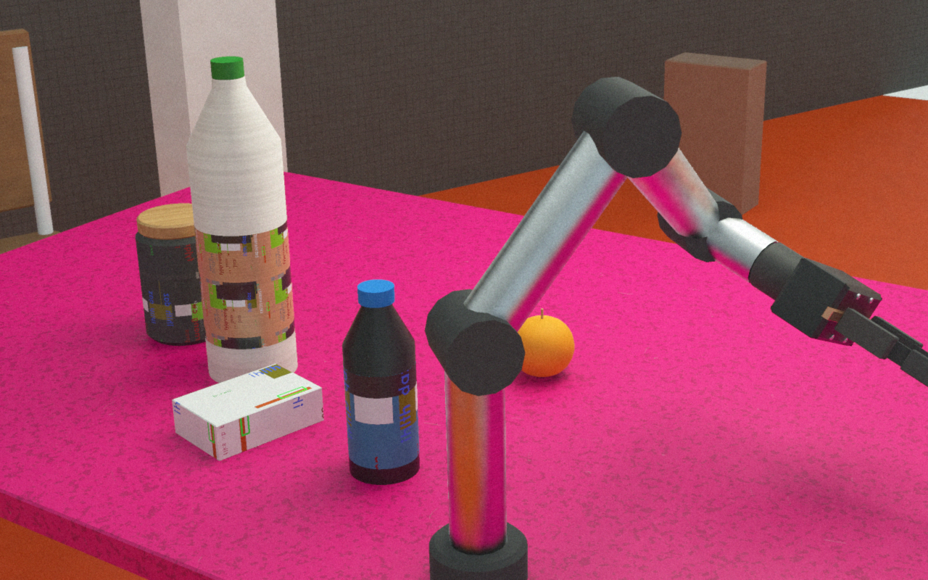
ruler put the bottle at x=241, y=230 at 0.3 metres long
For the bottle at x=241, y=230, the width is 0.086 metres.
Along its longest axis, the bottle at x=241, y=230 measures 0.3 metres.
